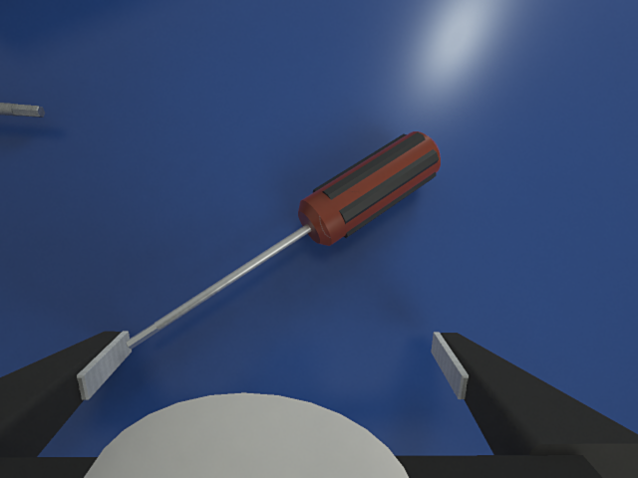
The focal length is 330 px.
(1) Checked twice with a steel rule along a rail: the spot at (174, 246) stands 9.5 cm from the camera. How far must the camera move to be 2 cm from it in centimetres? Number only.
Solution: 7.5
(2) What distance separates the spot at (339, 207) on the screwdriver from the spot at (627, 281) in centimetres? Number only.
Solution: 9.4
